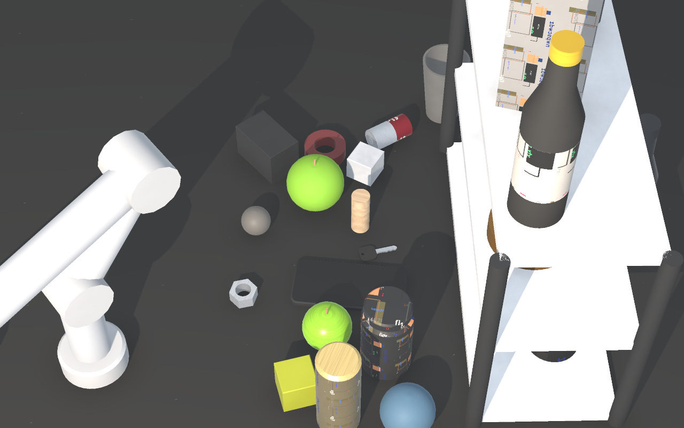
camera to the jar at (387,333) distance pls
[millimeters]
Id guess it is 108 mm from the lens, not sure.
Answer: about 1429 mm
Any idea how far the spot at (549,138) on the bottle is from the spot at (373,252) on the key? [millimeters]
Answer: about 526 mm
